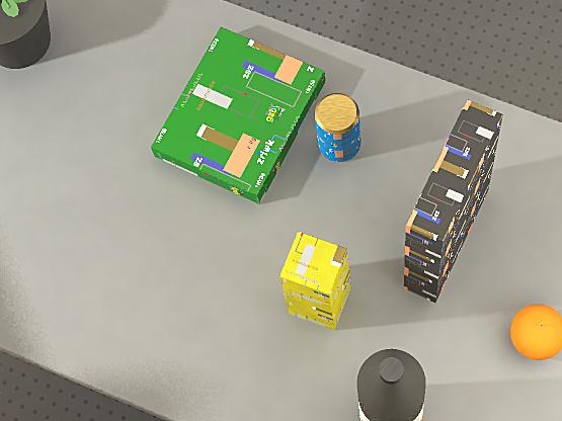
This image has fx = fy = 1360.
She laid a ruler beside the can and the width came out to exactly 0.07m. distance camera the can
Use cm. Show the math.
Actual size = 7.0 cm (given)
Edge pixels: (316, 127), (359, 127)
Size in pixels = 359 − 316 = 43 px
Depth = focal length × actual size ÷ size in pixels = 1360 × 7.0 ÷ 43 = 221.4 cm
